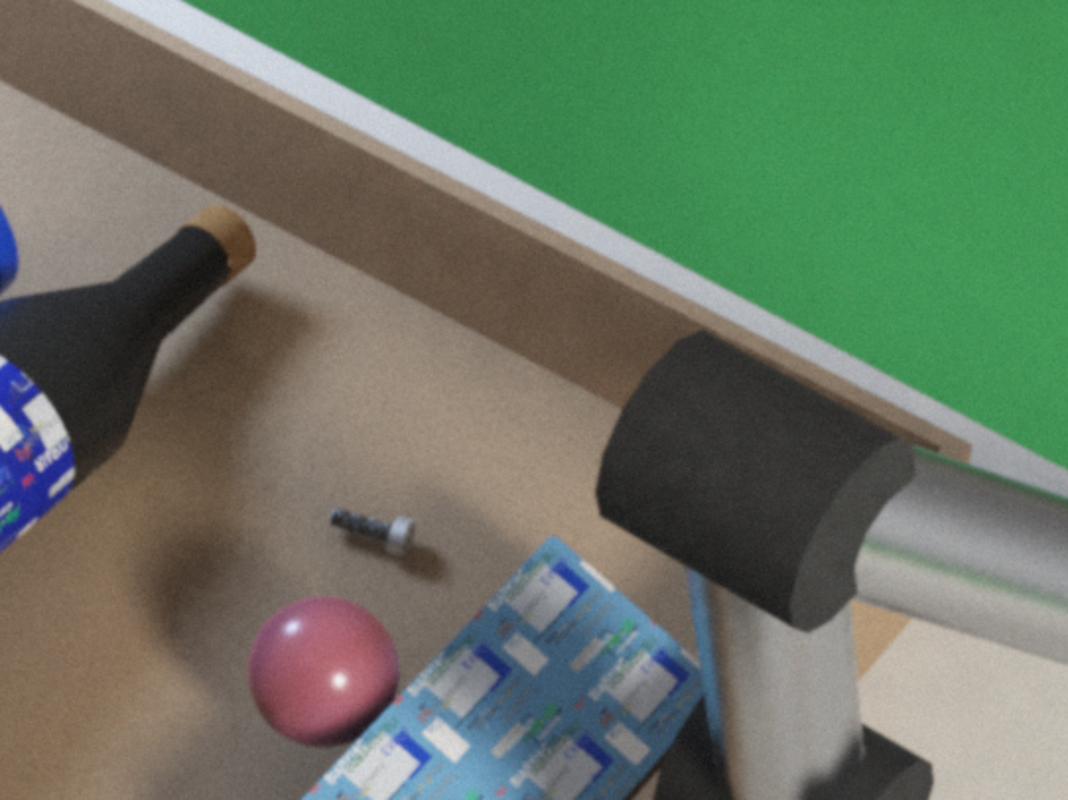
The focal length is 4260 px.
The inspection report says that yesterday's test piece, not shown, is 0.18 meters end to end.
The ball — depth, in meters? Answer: 1.56 meters
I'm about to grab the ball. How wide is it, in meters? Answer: 0.06 meters
